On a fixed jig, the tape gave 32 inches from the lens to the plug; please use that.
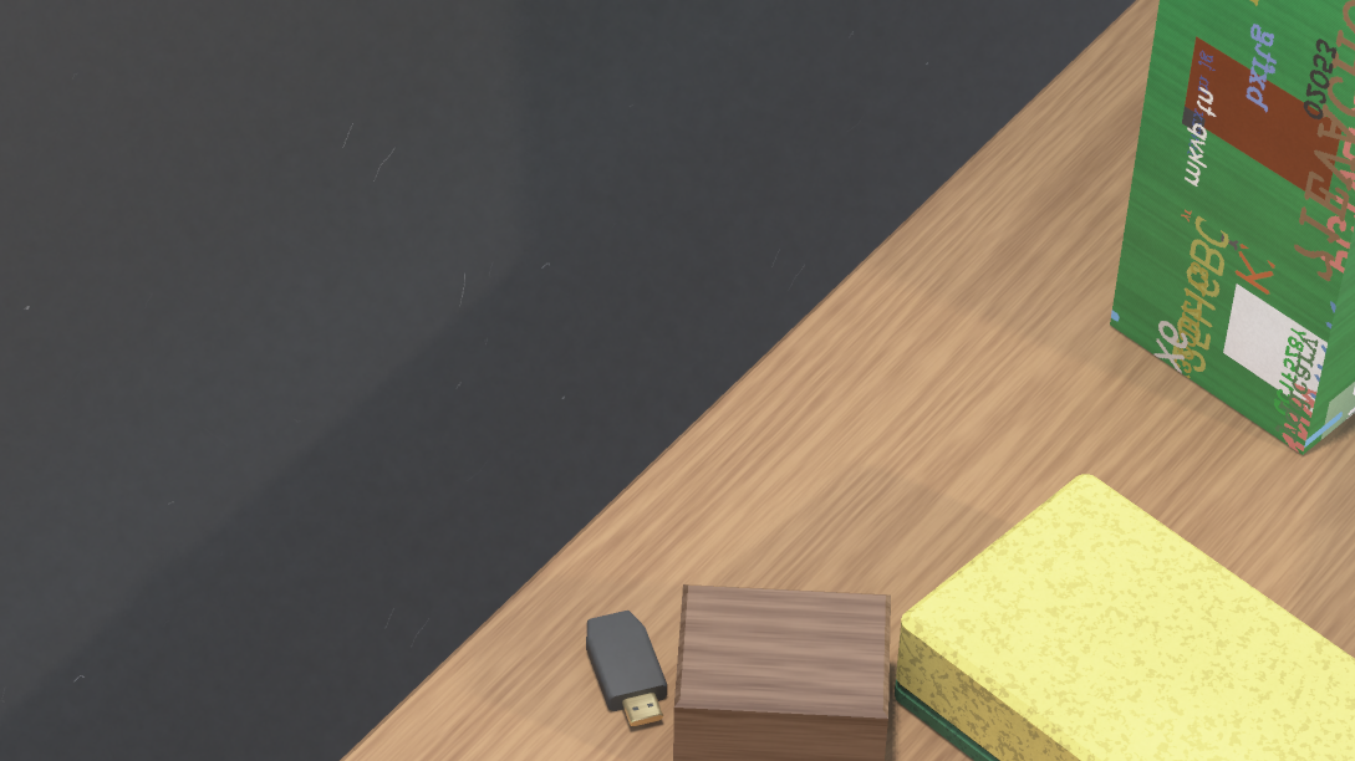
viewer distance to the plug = 32 inches
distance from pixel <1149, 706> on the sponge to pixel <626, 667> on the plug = 5 inches
